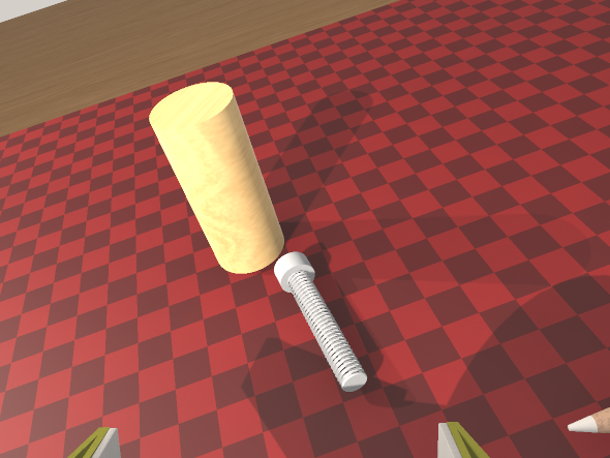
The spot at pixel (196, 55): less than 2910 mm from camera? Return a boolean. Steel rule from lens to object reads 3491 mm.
false

